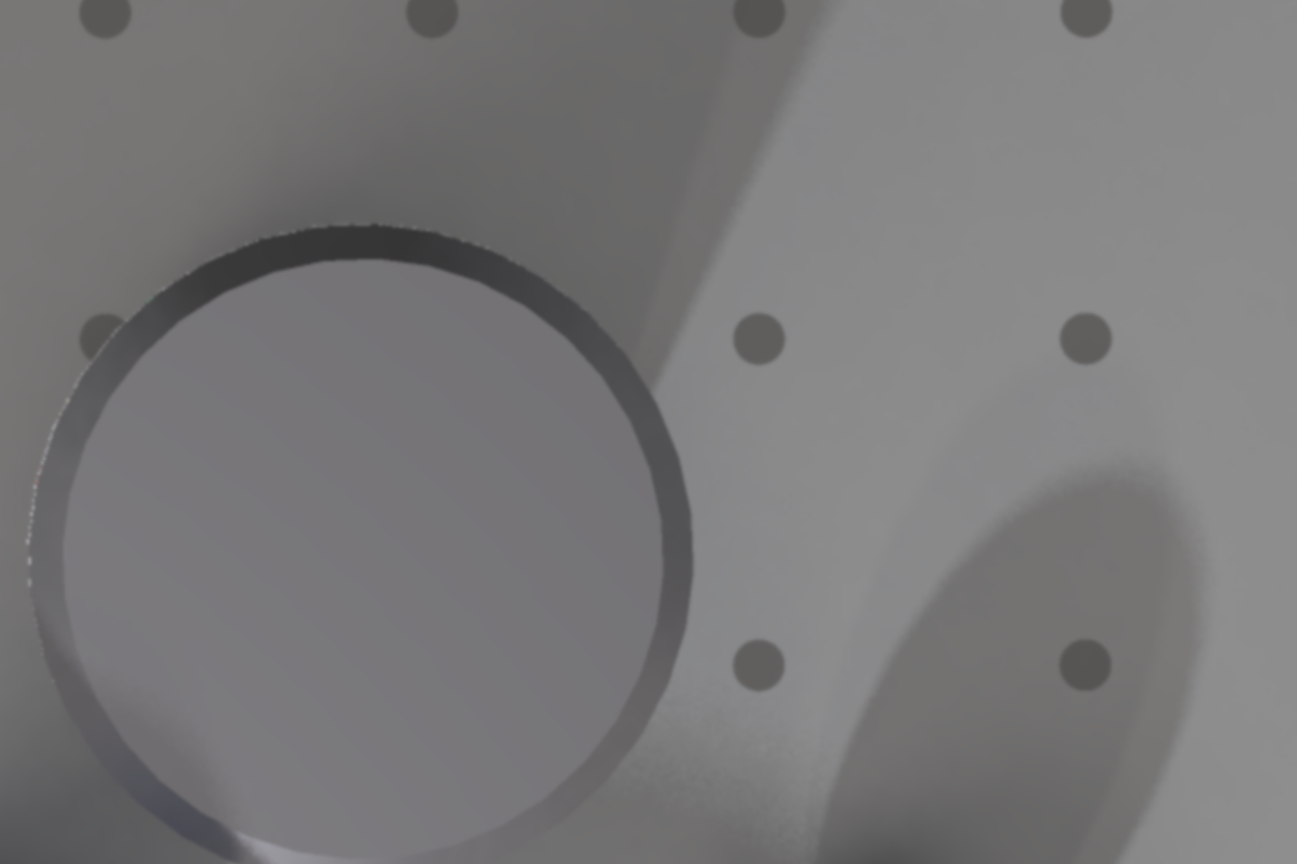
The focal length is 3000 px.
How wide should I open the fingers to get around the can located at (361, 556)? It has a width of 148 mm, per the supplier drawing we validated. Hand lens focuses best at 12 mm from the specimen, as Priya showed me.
148 mm
